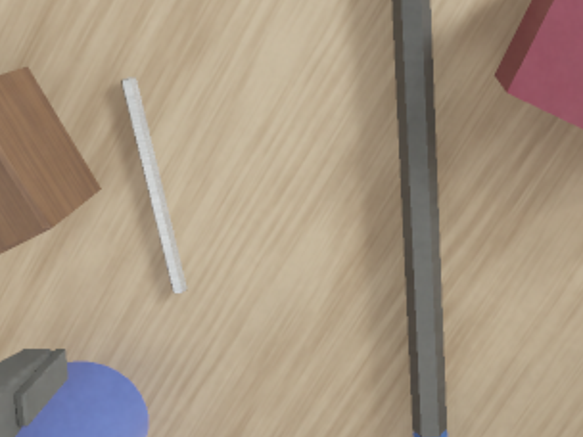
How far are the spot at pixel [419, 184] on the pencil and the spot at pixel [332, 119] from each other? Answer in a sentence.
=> The segment joining the spot at pixel [419, 184] on the pencil and the spot at pixel [332, 119] has a length of 26 mm.
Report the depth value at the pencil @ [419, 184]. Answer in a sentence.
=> The depth of the pencil @ [419, 184] is 200 mm.
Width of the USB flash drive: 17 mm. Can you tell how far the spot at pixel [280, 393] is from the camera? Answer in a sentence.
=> The z-distance from the camera to the spot at pixel [280, 393] is 229 mm.
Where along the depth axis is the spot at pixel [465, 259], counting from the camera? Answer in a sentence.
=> In camera coordinates, the spot at pixel [465, 259] has a depth of 212 mm.
